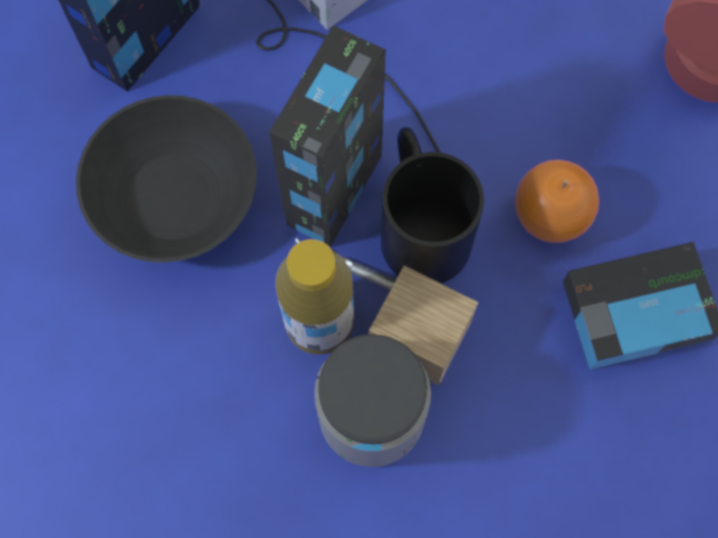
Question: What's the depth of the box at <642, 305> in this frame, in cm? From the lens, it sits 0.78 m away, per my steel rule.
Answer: 78 centimeters, as you mentioned.

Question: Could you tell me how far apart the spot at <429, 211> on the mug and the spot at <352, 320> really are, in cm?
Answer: I get 10.9 centimeters.

